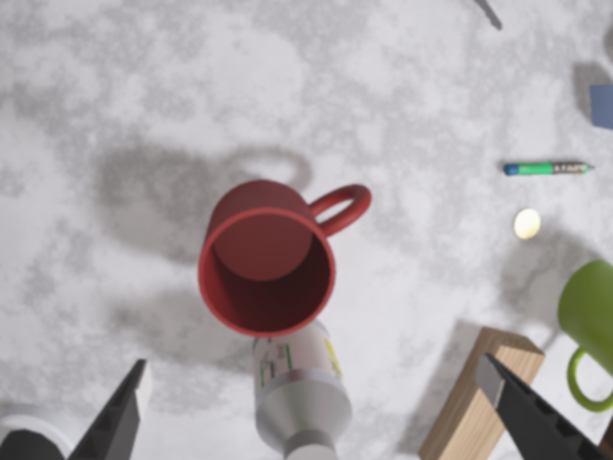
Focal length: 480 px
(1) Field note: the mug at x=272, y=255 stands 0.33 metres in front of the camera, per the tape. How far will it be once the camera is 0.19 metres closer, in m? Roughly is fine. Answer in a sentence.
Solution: Going by the figure you gave, it's 0.14 metres.
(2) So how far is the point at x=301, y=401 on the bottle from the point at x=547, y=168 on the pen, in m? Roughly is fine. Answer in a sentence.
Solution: It comes to 0.24 metres.
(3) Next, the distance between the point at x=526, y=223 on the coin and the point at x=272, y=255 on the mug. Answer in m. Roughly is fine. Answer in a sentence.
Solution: It comes to 0.2 metres.
